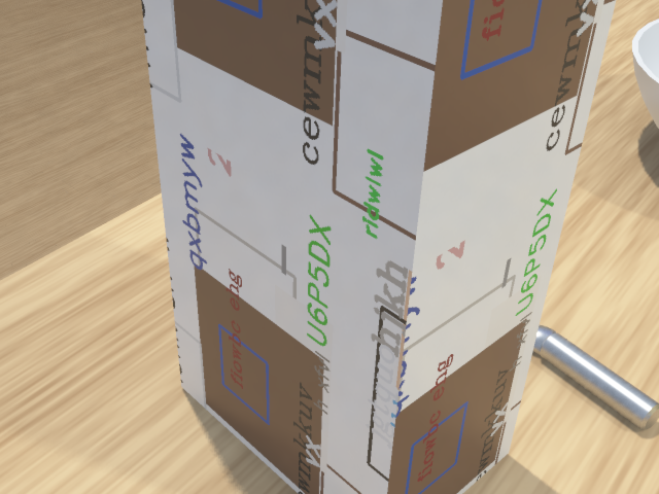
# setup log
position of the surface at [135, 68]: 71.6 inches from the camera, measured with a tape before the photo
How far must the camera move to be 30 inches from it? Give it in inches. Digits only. 41.6
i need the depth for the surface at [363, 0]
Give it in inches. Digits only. 4.5
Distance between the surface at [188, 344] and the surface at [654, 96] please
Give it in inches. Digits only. 7.6
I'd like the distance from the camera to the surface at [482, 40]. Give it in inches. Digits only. 4.5
